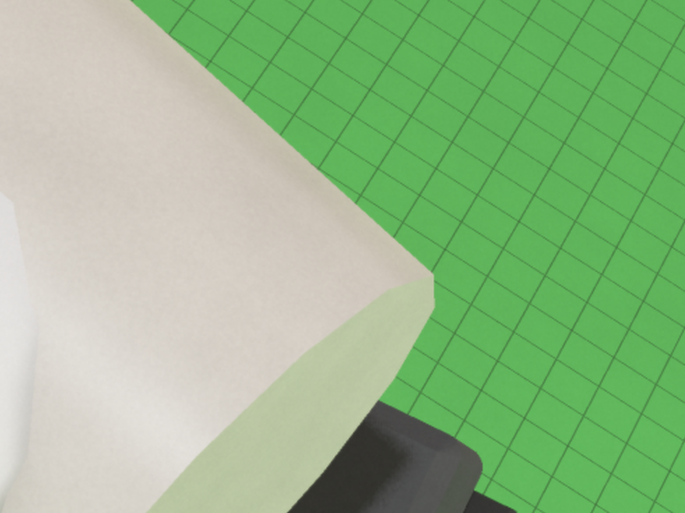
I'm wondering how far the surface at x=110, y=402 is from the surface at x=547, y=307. 84.7 centimetres.
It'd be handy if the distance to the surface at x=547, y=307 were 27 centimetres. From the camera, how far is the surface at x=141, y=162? 56.5 centimetres.
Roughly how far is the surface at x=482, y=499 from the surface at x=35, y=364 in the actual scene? 20.1 centimetres.
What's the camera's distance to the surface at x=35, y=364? 55.1 centimetres.
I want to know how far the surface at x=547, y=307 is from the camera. 139 centimetres.
